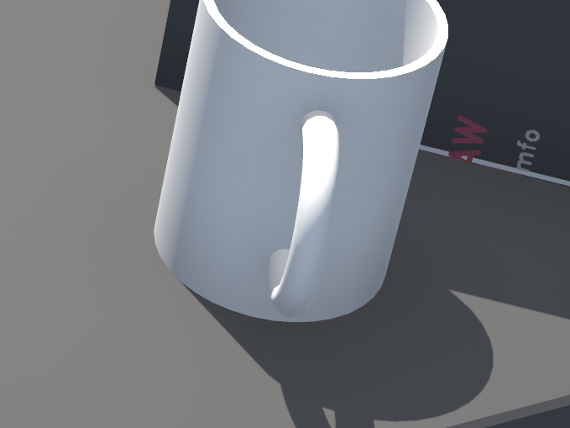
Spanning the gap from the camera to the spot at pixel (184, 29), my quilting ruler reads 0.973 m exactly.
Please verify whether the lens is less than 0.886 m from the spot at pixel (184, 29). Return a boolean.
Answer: false
